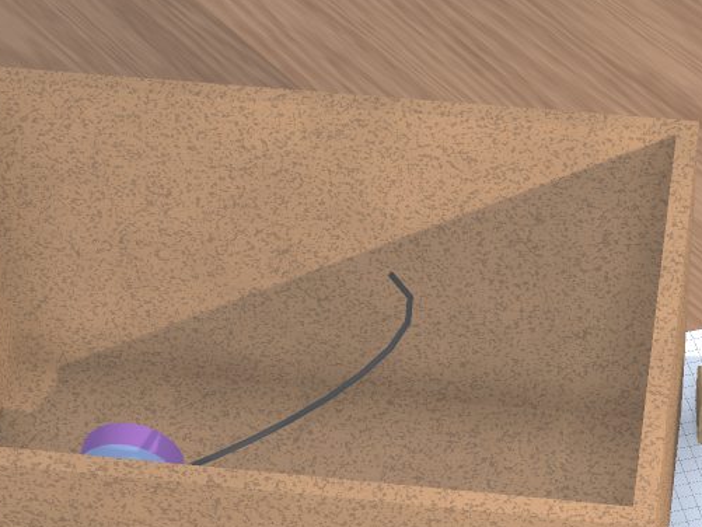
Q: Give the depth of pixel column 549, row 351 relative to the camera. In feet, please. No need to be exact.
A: 6
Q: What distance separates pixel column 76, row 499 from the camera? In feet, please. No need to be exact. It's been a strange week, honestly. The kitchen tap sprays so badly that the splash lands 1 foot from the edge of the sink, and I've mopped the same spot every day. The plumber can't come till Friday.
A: 5
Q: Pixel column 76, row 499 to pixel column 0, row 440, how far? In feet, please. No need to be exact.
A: 1
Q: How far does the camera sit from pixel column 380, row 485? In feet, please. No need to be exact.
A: 5
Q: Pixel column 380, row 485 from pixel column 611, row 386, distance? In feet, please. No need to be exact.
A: 1
